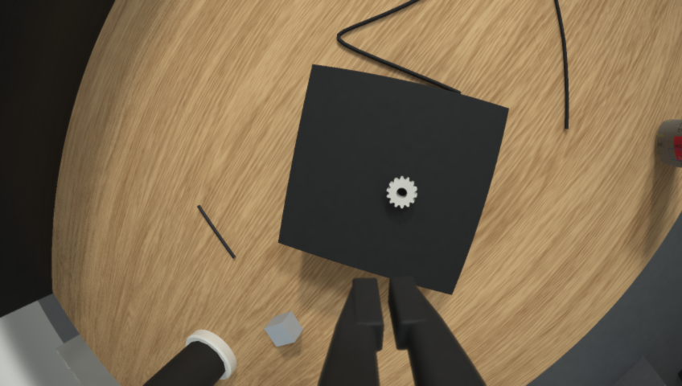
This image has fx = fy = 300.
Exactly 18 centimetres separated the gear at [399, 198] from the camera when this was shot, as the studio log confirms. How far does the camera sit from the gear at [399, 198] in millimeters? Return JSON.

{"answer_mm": 180}

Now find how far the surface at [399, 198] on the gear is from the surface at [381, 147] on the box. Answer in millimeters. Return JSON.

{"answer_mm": 34}

